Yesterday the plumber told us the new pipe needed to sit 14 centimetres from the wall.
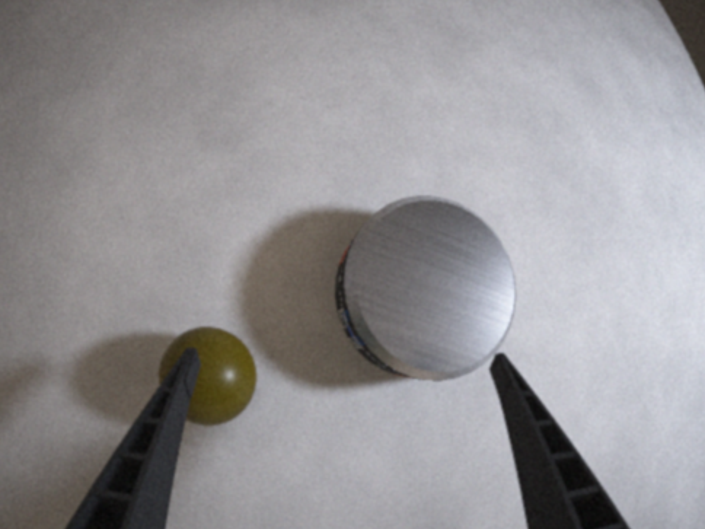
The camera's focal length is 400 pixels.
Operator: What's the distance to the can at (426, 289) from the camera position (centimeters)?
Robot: ~17.2 centimetres
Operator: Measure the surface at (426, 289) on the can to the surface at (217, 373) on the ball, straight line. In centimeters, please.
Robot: ~9.3 centimetres
